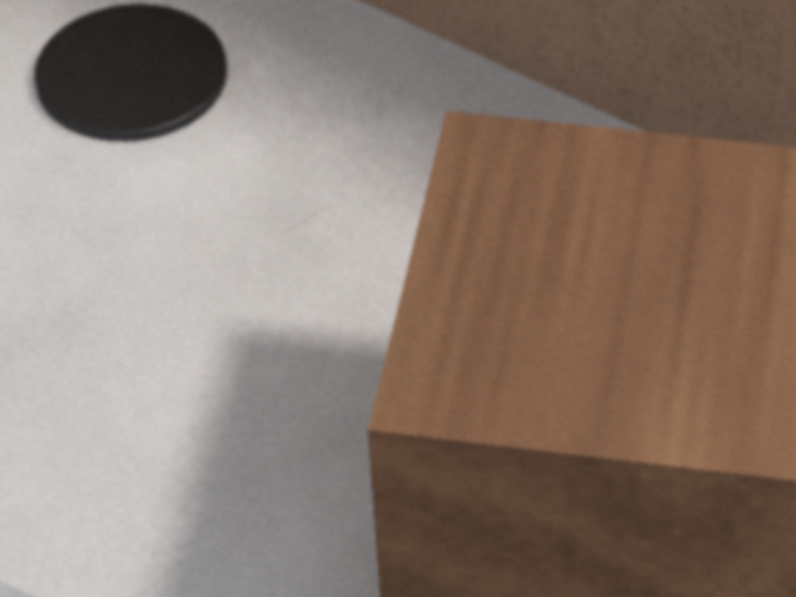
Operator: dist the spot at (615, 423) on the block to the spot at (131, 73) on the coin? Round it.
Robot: about 12 cm
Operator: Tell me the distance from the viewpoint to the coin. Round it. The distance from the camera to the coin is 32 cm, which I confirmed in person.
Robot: 32 cm
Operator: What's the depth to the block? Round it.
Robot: about 23 cm
